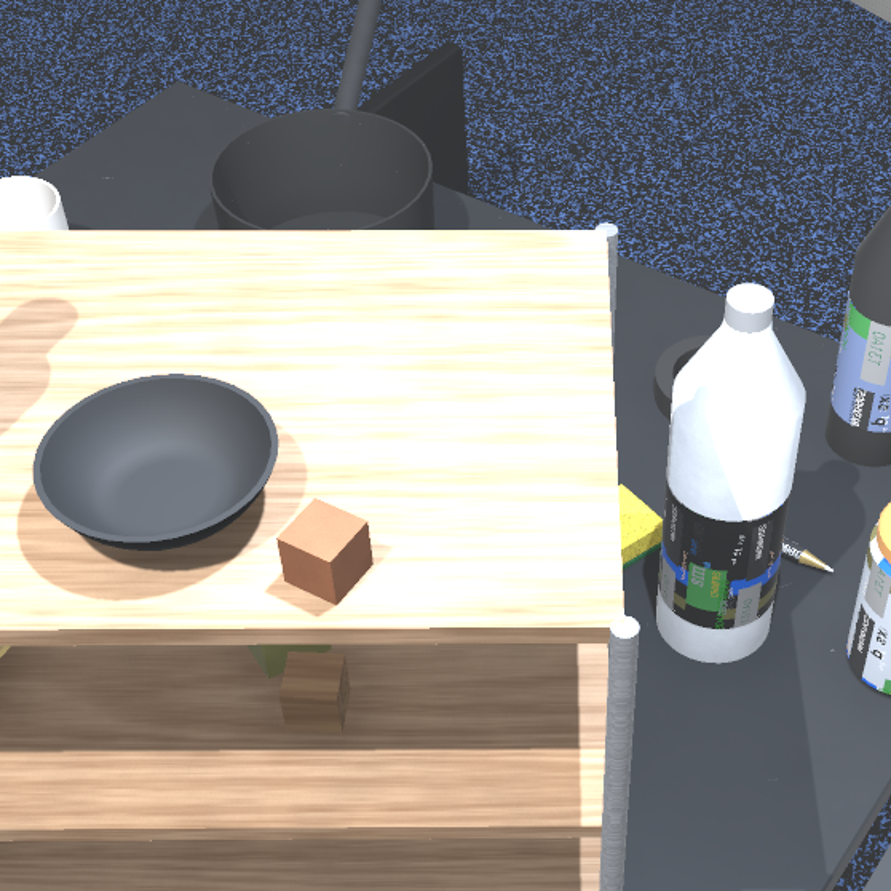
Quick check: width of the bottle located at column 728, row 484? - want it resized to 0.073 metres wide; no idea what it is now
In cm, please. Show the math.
Depth ≈ 106.5 cm
Edges: (667, 463), (790, 482)
Size in pixels = √((790 - 667)² + (482 - 463)²) = 124 px
Focal length ≈ 1570 px
Actual size = depth × size in pixels / focal length = 106.5 × 124 / 1570 = 8.4 cm
